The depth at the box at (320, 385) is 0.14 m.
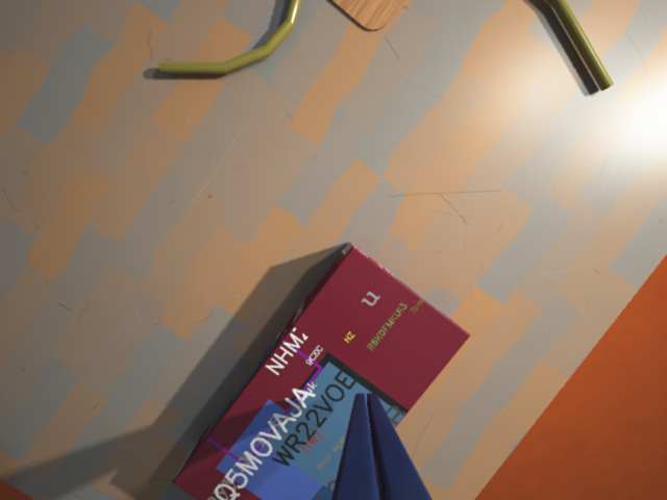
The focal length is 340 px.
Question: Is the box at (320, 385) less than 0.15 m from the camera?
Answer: yes

